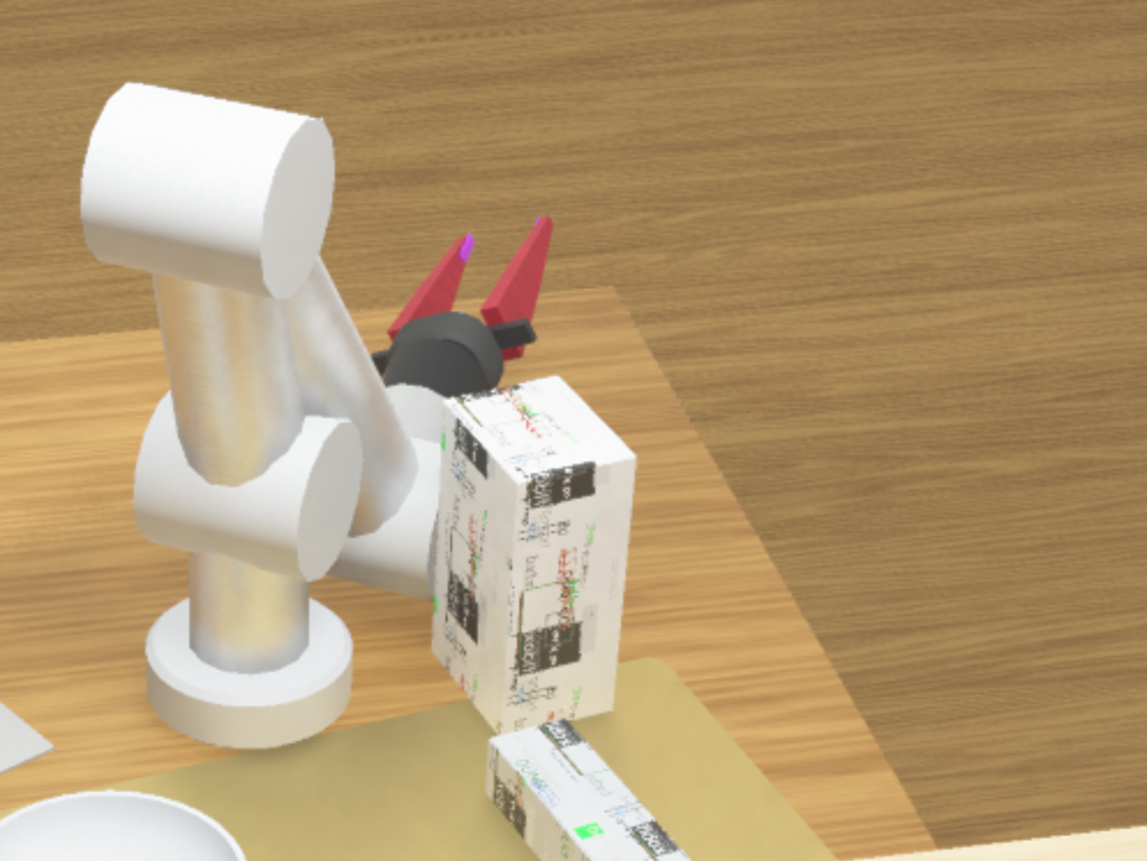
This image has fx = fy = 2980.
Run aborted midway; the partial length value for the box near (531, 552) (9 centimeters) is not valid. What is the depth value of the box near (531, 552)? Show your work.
Physical span ≈ 18.1 cm
Edges: (525, 727), (542, 379)
Span in the image = √((542 - 525)² + (727 - 379)²) = 348 px
Depth = focal length · physical span / span in the image = 2980 · 18.1 / 348 = 155.0 cm
